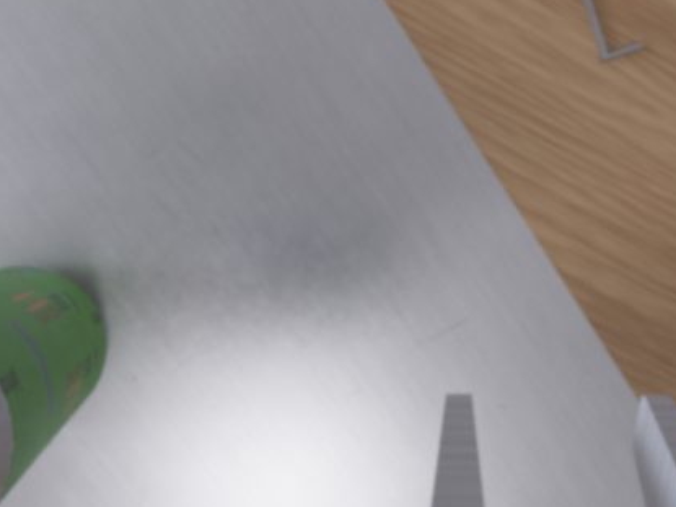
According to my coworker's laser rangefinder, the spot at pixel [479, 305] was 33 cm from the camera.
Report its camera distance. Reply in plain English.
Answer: That's 33 cm.
